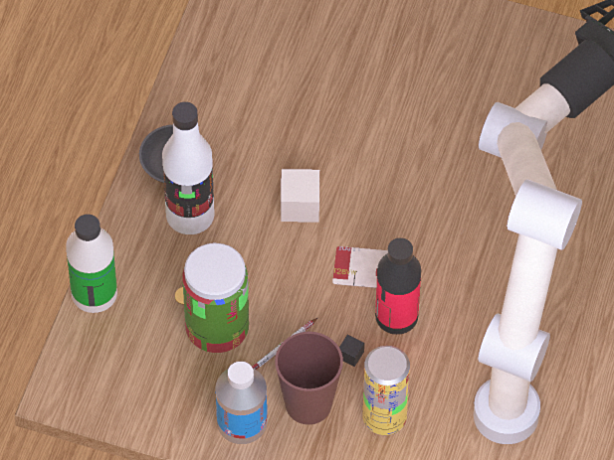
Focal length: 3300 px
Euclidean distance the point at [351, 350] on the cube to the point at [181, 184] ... 29 cm.
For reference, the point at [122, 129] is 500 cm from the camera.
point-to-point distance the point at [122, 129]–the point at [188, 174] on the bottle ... 113 cm.
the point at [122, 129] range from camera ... 500 cm.
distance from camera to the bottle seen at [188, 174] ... 389 cm.
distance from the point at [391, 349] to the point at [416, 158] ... 37 cm.
